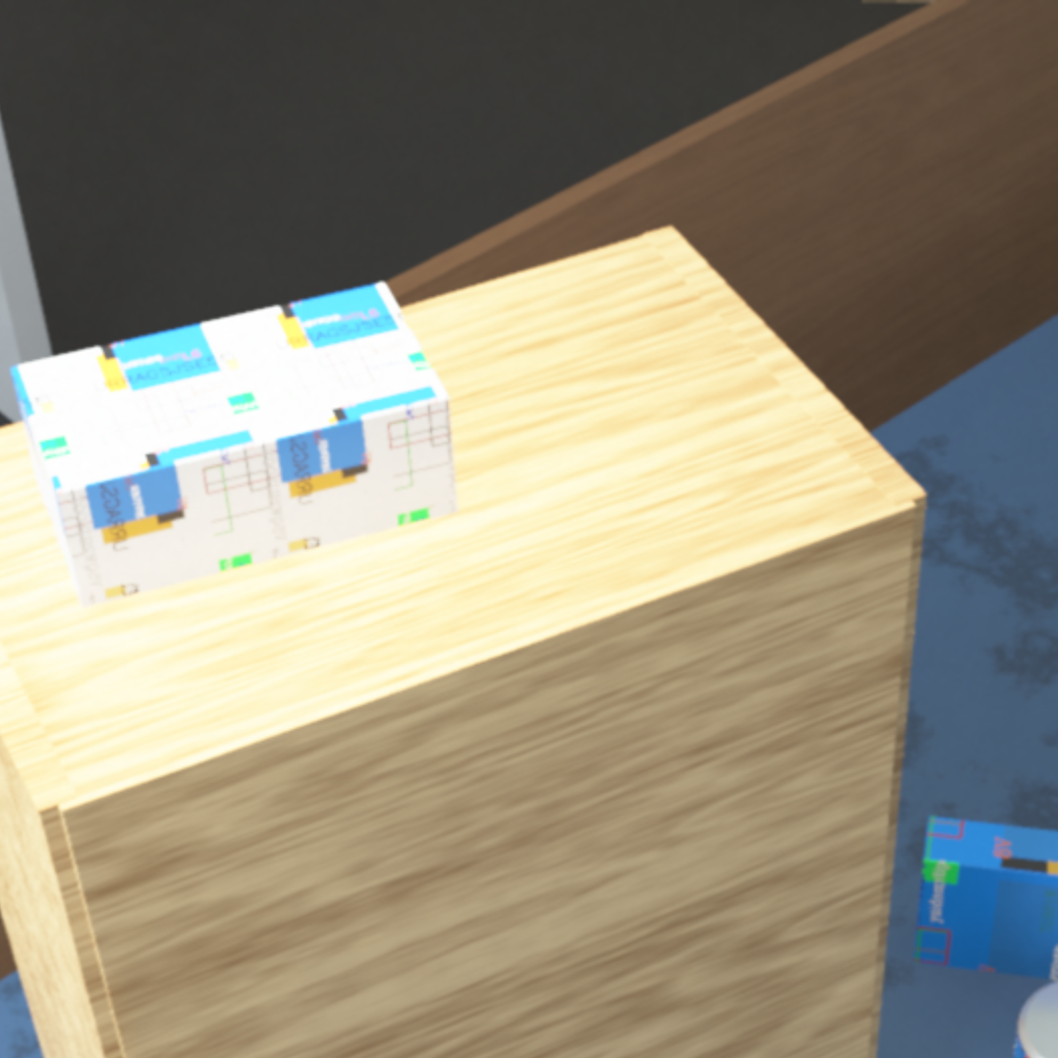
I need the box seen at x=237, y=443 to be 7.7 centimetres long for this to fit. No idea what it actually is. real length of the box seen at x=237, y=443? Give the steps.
Distance from the camera ~ 103.0 cm
Opposite edges: (41, 489), (443, 389)
Size in the image = sqrt((443 - 41)**2 + (489 - 389)**2) = 414 px
Focal length ~ 2480 px
Physical size = distance from the camera * size in the image / focal length = 103.0 * 414 / 2480 = 17.2 cm
